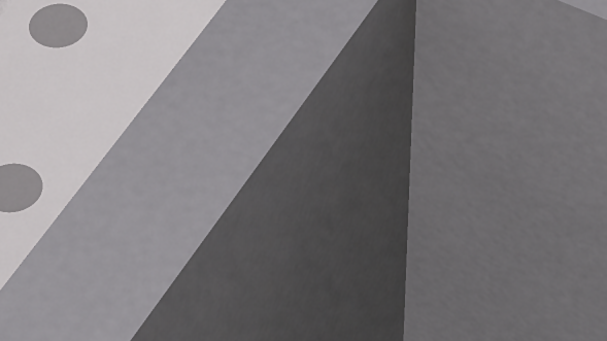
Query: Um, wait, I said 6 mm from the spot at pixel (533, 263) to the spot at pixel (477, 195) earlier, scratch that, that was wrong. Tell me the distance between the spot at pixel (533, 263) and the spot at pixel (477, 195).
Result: Measured in 3D, the distance from the spot at pixel (533, 263) to the spot at pixel (477, 195) is 7 mm.
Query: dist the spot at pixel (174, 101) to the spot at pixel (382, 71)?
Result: The direct distance between the spot at pixel (174, 101) and the spot at pixel (382, 71) works out to 19 mm.
